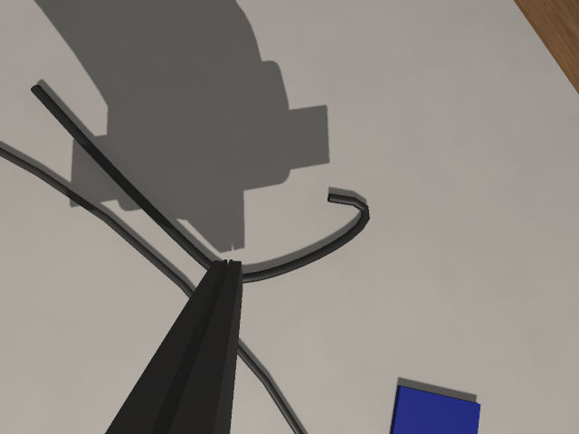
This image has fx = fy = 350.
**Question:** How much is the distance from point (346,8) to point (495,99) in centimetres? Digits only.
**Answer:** 11.8

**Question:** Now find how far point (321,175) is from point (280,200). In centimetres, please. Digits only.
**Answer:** 2.9

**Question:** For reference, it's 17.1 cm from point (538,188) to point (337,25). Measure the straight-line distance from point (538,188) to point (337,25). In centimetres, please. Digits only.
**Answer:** 17.1

